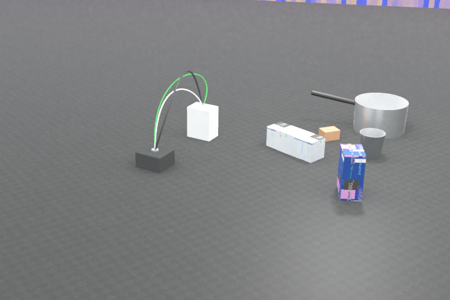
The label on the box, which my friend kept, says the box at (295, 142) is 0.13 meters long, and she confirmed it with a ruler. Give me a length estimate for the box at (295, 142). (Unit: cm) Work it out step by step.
Physical size = 13.0 cm (given)
Answer: 13.0 cm
